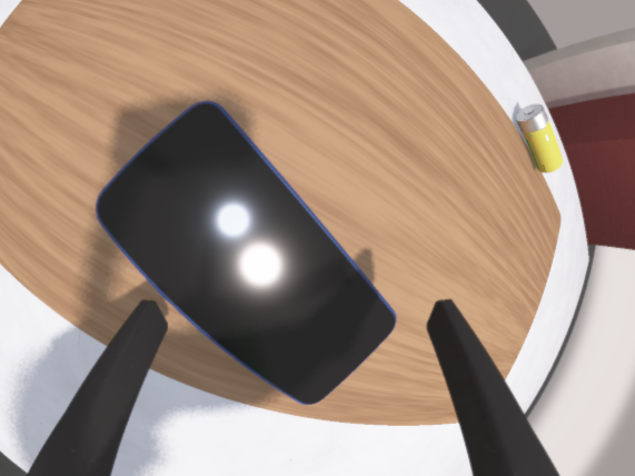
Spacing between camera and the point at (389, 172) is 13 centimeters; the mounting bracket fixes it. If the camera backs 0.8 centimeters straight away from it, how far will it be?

13.8 centimeters.

